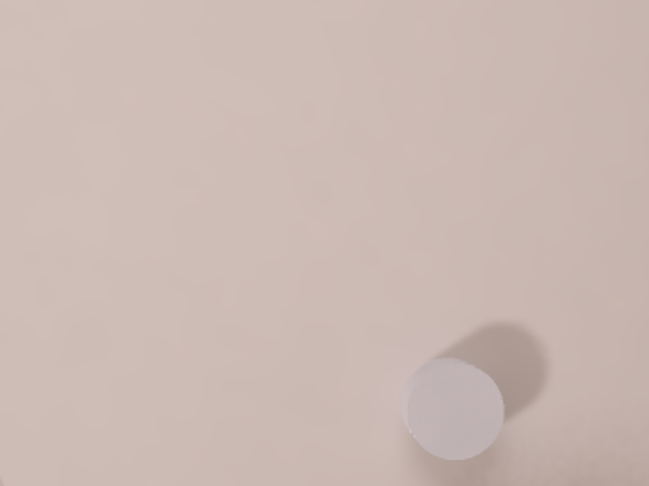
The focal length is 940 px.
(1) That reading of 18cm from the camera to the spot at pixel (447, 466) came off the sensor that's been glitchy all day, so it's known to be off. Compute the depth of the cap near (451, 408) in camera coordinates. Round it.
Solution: The cap near (451, 408) is at a depth of 26cm.
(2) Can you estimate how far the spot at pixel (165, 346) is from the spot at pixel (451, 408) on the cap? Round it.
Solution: Measured point to point, the spot at pixel (451, 408) on the cap and the spot at pixel (165, 346) are 8cm apart.
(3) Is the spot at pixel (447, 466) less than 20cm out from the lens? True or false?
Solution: false
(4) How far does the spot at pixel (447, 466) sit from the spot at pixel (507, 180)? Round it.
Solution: A string stretched from the spot at pixel (507, 180) to the spot at pixel (447, 466) would measure 8cm.
